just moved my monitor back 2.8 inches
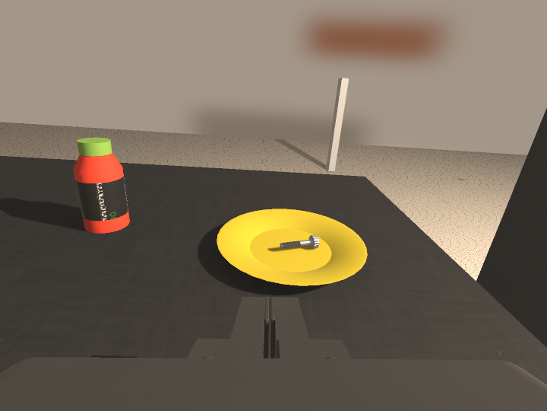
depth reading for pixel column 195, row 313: 8.8 inches
